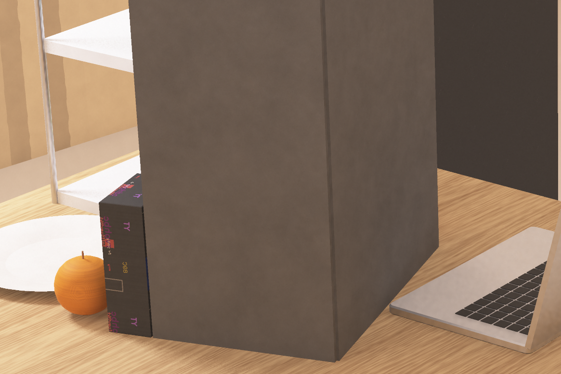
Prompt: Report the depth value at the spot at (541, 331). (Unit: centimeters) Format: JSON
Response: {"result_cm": 264}

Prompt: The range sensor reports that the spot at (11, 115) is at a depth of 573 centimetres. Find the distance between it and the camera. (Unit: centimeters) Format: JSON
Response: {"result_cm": 573}

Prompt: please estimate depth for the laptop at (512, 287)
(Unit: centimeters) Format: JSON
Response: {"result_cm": 279}

